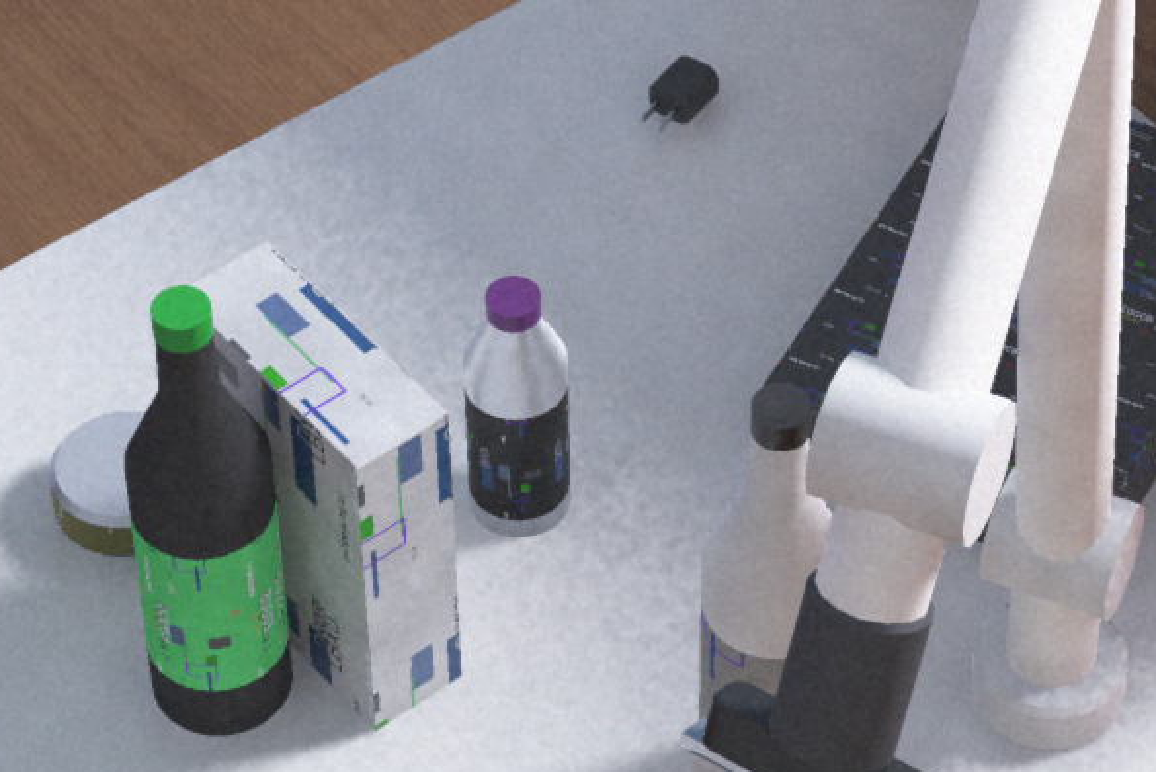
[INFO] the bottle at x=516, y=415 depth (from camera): 2.44 metres
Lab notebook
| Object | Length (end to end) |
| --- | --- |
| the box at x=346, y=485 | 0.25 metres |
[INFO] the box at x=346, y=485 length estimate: 0.25 metres
